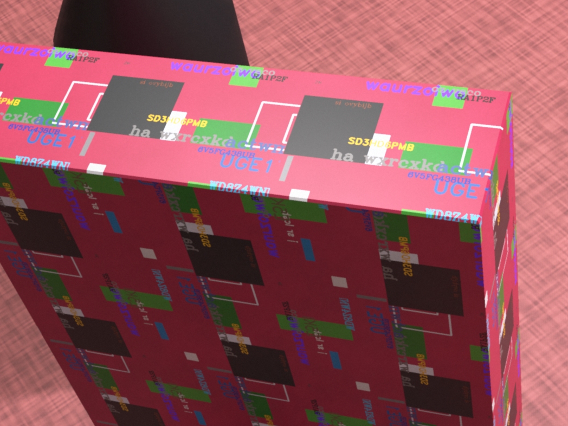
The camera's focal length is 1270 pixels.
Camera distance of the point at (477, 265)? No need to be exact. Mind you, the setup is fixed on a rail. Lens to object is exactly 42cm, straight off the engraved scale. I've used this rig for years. 42cm
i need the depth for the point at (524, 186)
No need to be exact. about 79cm
